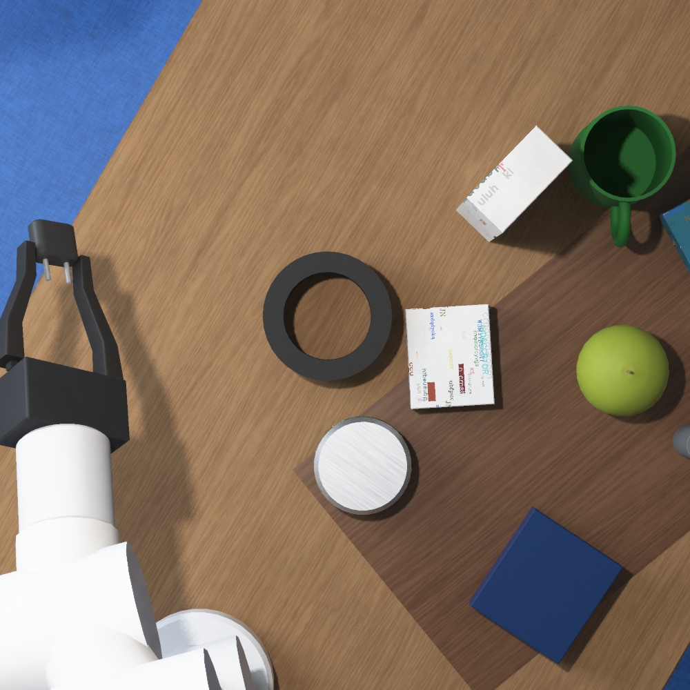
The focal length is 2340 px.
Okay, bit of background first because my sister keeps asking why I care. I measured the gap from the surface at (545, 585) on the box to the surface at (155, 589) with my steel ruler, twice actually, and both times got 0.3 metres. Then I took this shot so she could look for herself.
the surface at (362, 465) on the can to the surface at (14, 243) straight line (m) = 0.9
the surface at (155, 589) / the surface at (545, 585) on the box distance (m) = 0.3
